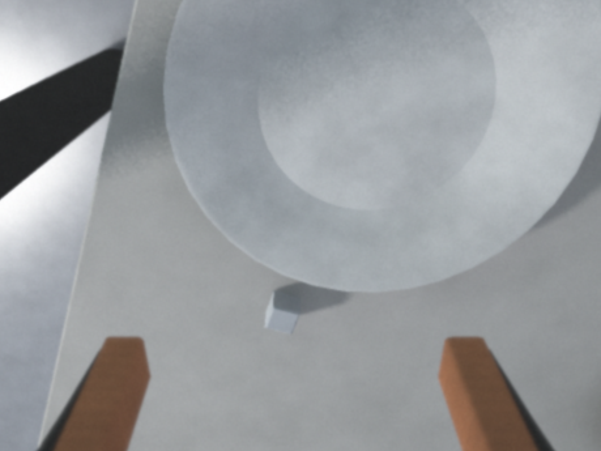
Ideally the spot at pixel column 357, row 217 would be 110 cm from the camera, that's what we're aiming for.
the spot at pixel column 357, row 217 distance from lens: 34 cm
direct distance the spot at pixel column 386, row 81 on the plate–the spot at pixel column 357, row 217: 9.2 cm
